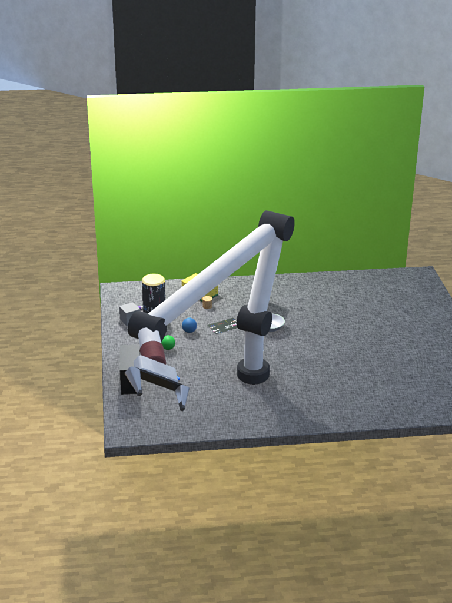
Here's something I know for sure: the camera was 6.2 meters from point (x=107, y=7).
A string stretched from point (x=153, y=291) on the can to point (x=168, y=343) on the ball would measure 0.17 meters.
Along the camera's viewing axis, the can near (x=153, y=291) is 2.73 meters out.
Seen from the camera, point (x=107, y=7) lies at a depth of 6.2 meters.
